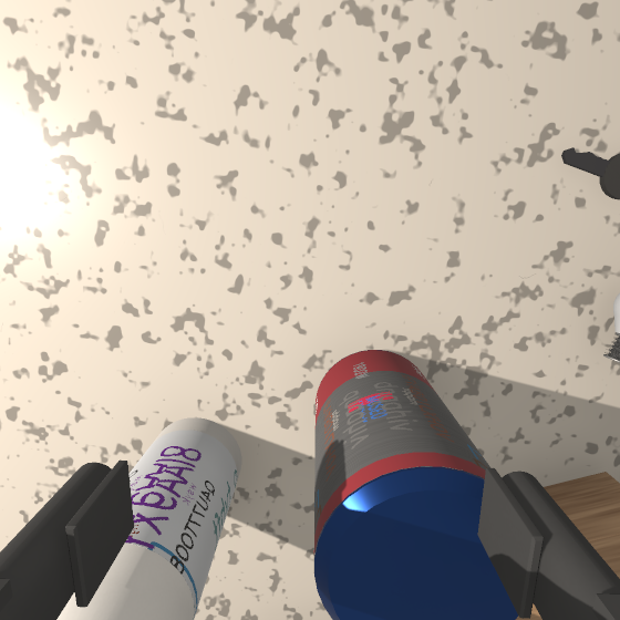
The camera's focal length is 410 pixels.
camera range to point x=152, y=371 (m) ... 0.23
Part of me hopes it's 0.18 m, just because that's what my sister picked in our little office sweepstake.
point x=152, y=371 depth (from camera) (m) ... 0.23
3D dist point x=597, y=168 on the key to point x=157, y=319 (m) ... 0.24
